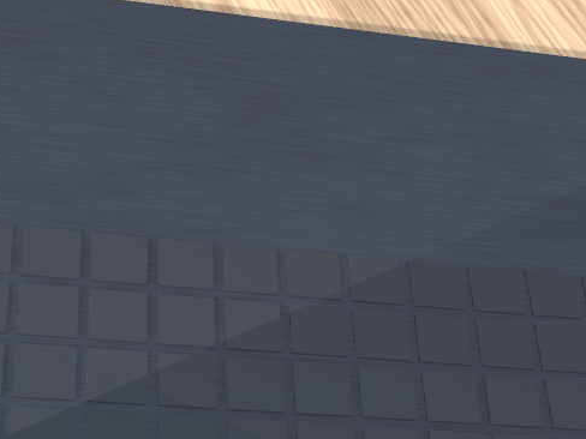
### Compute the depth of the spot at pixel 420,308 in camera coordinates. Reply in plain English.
It's roughly 0.425 m from the lens.

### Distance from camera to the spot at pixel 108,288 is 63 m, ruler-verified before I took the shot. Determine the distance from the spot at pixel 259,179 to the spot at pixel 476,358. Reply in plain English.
Straight line: 0.085 m.

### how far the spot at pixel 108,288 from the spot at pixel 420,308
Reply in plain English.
approx 0.092 m

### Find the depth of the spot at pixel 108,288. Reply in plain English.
63 m can't be right. It looks like about 0.404 m.

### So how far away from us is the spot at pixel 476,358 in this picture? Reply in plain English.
It's about 0.42 m away.

